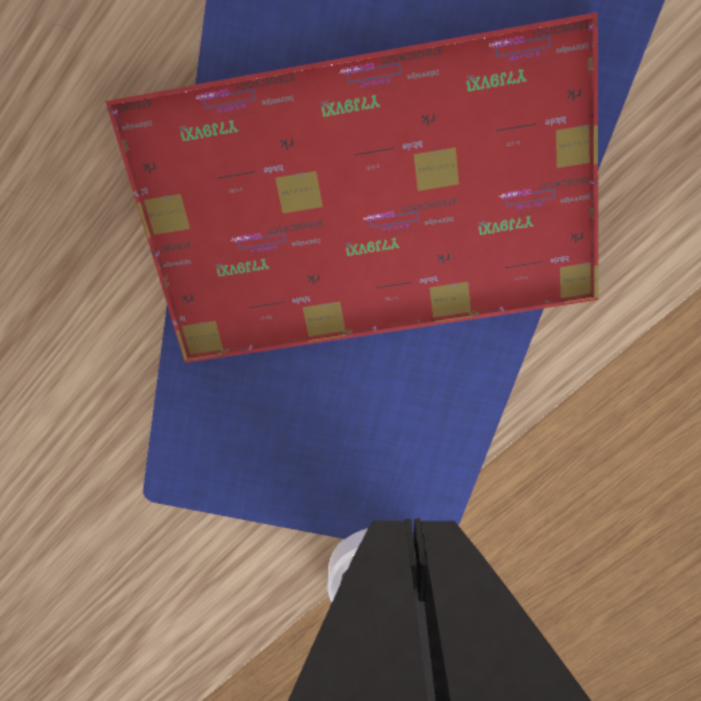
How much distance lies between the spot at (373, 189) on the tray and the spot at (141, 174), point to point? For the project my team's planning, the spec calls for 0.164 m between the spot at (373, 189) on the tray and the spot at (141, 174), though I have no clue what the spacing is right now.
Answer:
0.138 m
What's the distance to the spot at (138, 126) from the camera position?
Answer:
0.353 m
